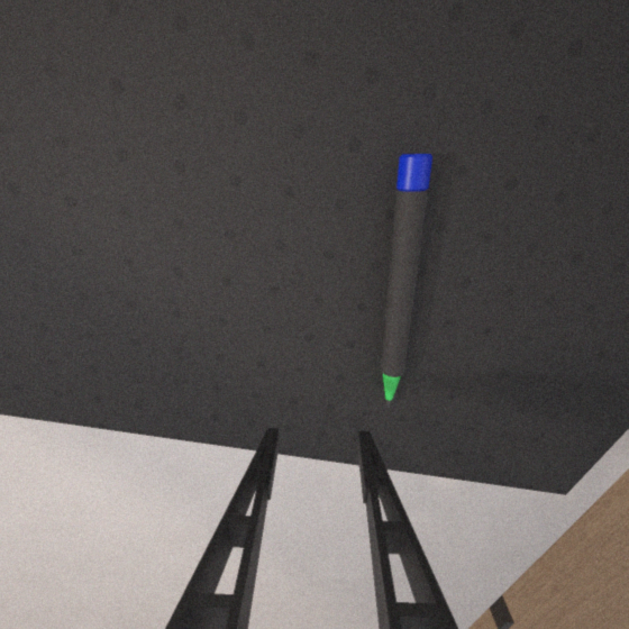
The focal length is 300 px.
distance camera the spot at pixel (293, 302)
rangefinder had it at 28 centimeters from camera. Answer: 28 centimeters.
